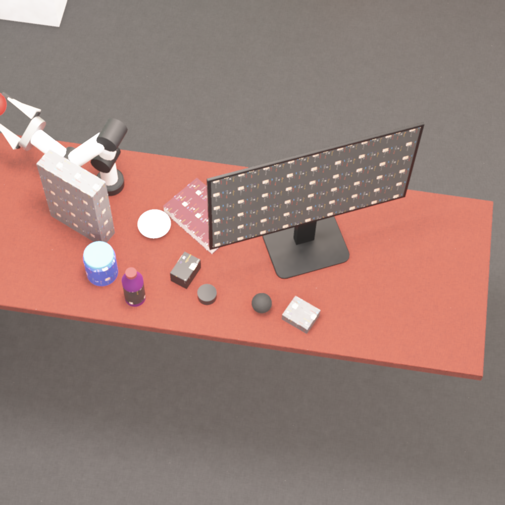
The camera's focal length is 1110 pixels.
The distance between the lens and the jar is 3.02 m.
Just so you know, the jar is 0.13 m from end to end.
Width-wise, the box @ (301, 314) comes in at 0.09 m.
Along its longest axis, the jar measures 0.13 m.
